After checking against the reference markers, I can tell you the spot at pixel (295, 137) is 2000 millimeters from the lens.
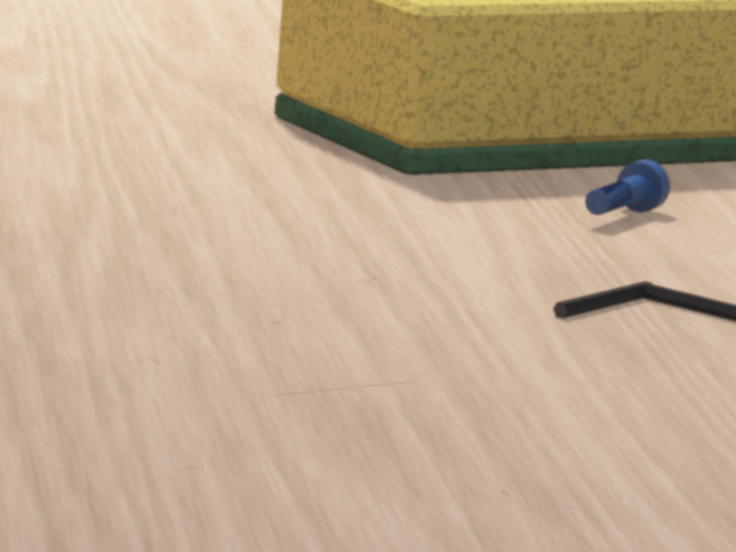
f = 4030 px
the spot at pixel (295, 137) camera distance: 2000 millimeters
